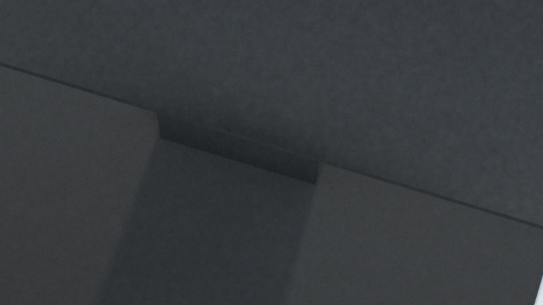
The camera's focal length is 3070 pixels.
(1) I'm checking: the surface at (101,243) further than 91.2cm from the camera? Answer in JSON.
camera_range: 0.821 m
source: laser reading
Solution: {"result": false}
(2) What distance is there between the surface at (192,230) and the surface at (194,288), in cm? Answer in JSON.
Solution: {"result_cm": 1.6}
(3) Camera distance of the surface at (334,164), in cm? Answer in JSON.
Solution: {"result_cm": 72.2}
